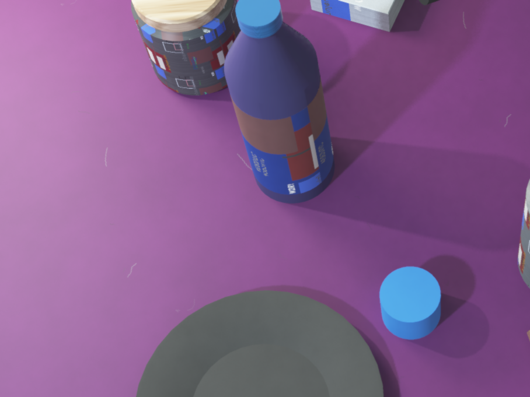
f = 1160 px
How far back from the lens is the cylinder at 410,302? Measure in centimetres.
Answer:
85.3cm
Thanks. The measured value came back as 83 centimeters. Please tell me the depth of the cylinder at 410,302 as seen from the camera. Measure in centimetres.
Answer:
83cm
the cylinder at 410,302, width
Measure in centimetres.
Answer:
4.3cm
